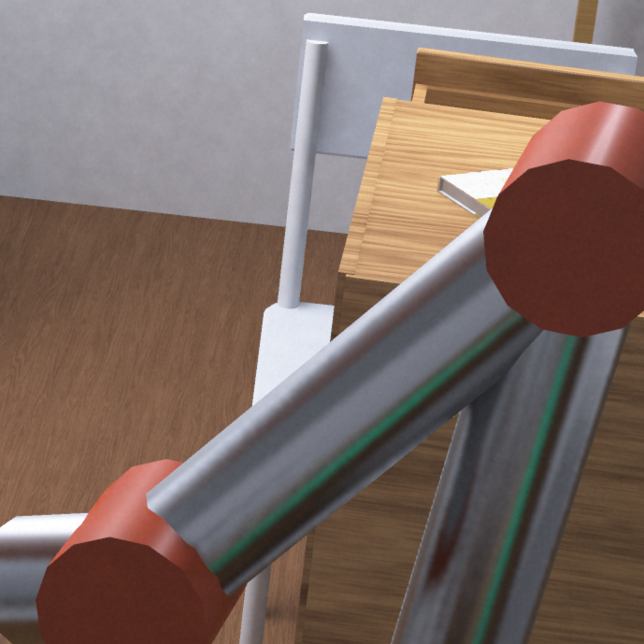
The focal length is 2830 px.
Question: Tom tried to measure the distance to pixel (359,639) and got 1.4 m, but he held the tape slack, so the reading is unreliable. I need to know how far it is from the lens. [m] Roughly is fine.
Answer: 1.6

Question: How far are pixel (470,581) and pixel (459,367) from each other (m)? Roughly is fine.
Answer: 0.1

